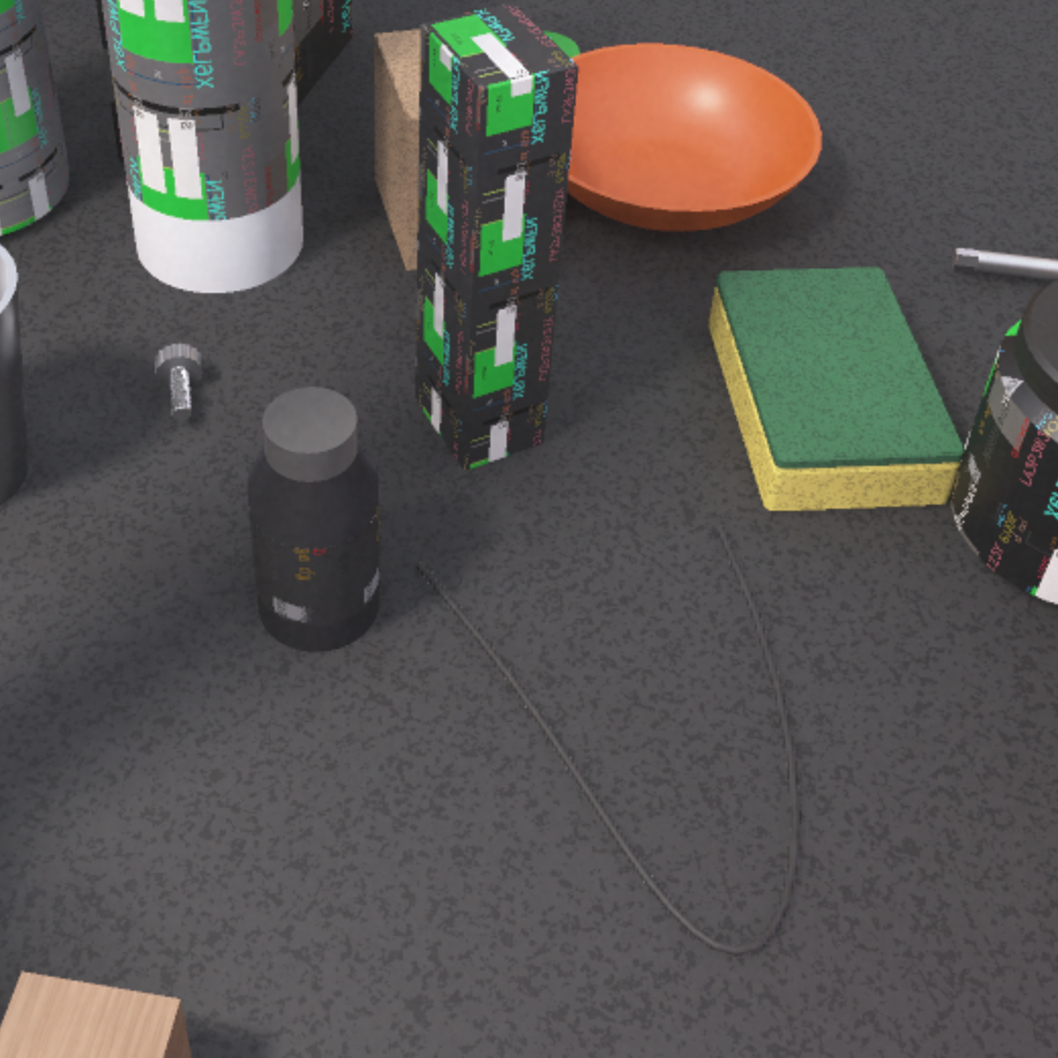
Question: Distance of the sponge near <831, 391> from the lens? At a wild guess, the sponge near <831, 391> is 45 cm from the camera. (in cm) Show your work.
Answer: Real span ~ 7.8 cm
Opposite edges: (736, 417), (923, 360)
Span in the image = sqrt((923 - 736)**2 + (417 - 360)**2) = 195 px
Focal length ~ 1520 px
Distance from the camera = focal length * real span / span in the image = 1520 * 7.8 / 195 = 60.8 cm
